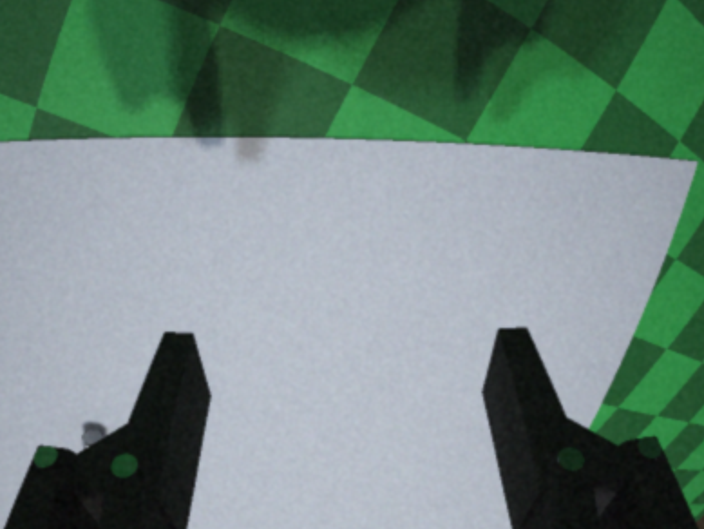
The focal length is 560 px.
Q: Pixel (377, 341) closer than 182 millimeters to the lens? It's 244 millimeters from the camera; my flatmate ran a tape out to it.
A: No
